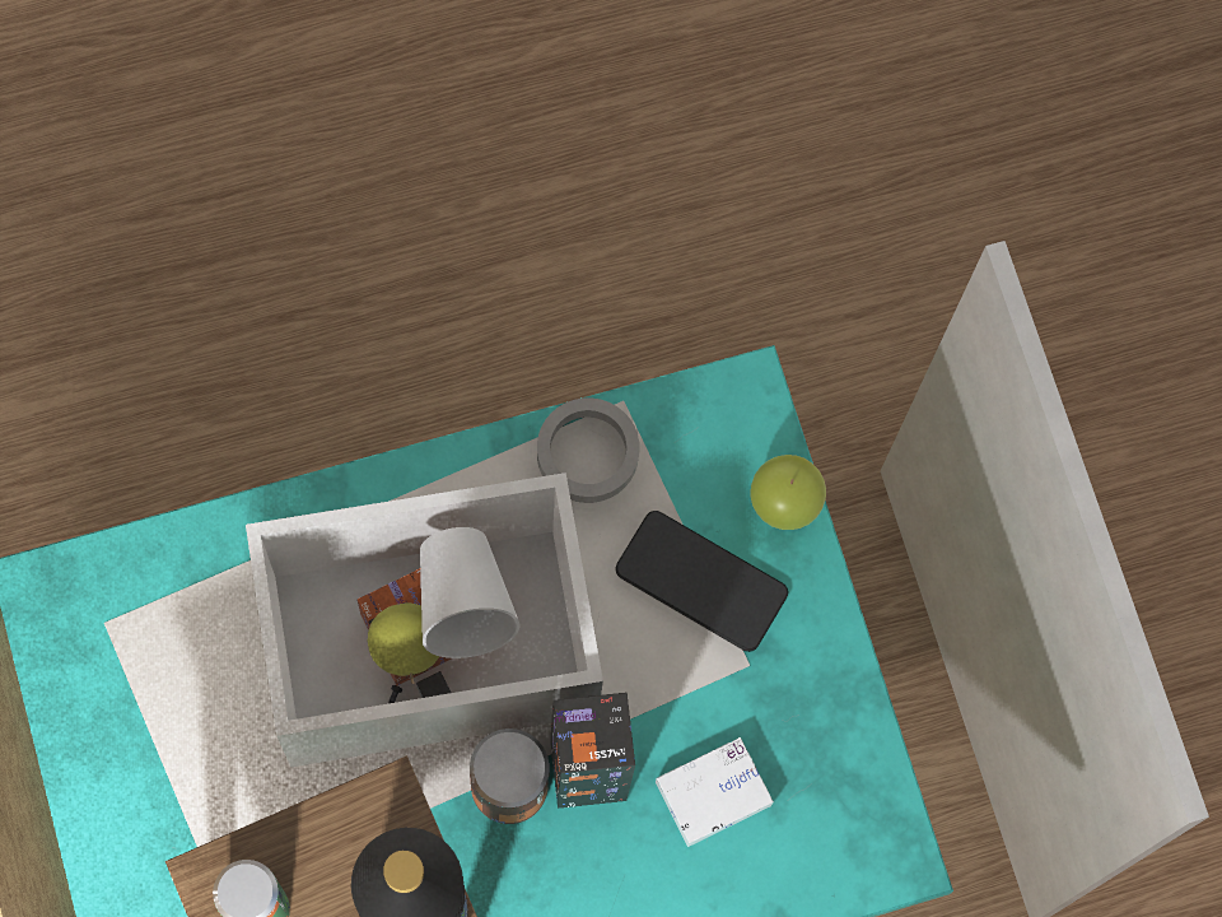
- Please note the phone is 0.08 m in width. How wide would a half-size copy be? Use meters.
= 0.04
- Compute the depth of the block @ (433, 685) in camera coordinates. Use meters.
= 2.81
